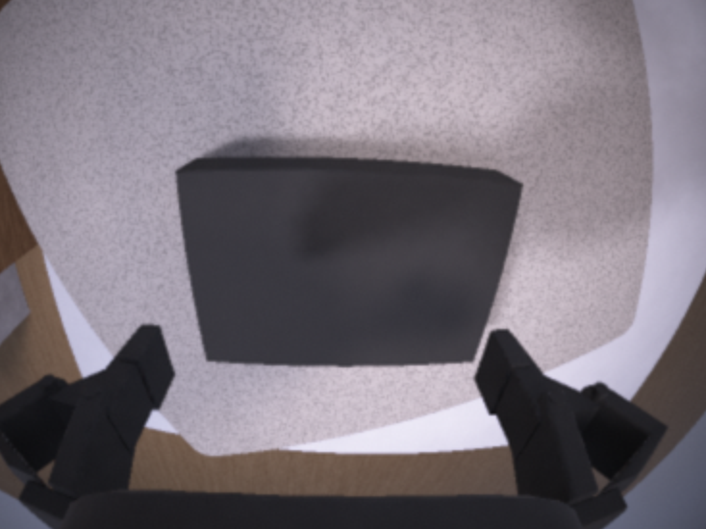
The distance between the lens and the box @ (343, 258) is 143 millimetres.
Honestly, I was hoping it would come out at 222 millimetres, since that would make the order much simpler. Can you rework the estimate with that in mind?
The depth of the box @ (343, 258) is 143 millimetres.
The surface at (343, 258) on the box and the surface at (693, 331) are 2663 millimetres apart.
